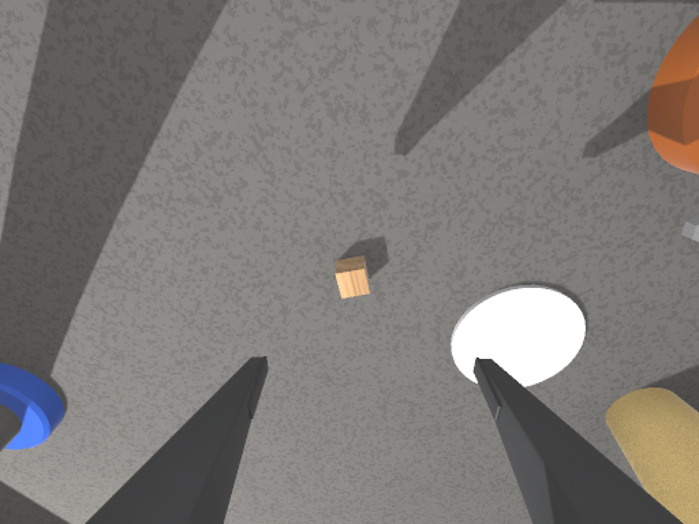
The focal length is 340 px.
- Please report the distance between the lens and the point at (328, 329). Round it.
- Looks like 11 in.
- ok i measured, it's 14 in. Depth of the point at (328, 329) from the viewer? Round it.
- Depth: 14 in.
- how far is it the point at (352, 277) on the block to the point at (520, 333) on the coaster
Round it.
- Straight line: 7 in.
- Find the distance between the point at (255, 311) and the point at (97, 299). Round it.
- It comes to 6 in.
